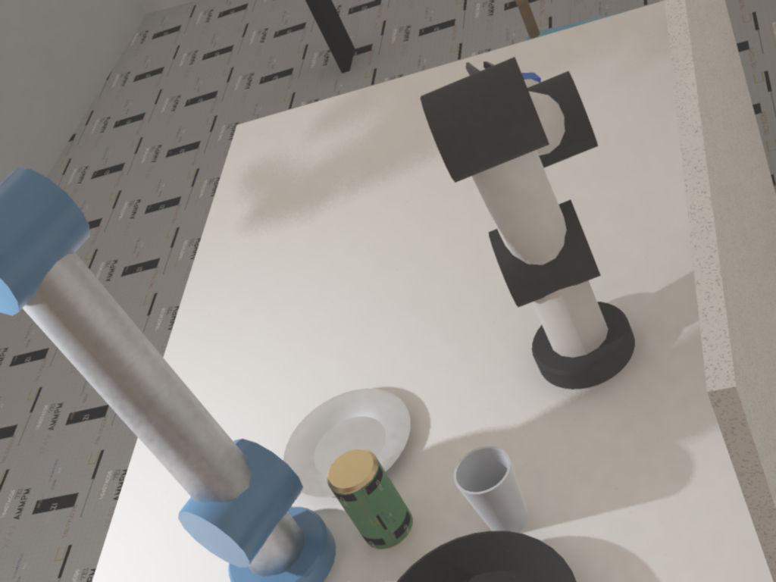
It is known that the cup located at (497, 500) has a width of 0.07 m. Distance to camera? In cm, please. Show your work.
True span = 7.0 cm, as given
Edge pixels: (467, 500), (518, 483)
Span in the image = √((518 − 467)² + (500 − 483)²) = 54 px
Focal length ≈ 1280 px
Depth = focal length × true span ÷ span in the image = 1280 × 7.0 ÷ 54 = 165.9 cm
